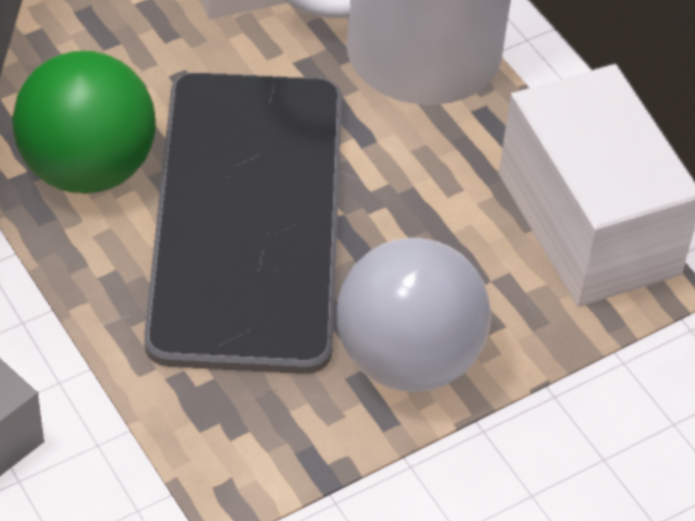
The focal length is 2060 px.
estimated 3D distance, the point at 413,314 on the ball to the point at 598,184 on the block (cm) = 10
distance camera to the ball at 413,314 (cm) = 73
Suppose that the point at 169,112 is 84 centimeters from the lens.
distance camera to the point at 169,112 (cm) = 84
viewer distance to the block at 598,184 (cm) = 77
